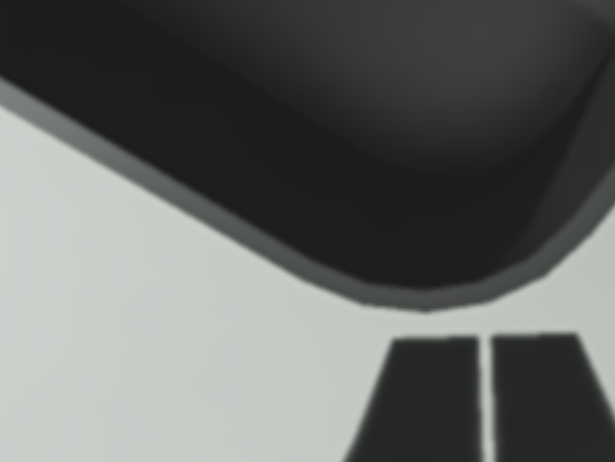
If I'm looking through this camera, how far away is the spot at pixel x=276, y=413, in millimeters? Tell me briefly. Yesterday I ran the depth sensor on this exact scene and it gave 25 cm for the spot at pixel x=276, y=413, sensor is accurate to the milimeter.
It's 250 mm away.

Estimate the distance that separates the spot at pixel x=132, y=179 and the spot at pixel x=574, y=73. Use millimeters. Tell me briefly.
I get 91 mm.

